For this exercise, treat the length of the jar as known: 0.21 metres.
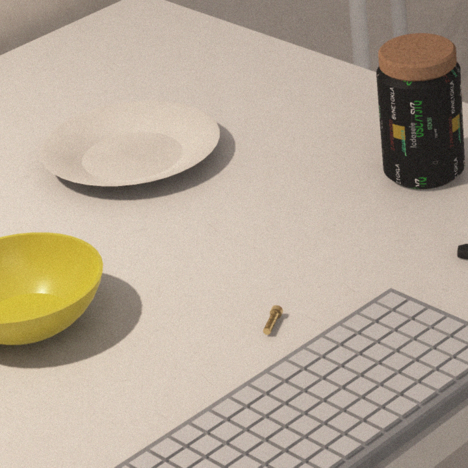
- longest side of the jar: 0.21 metres
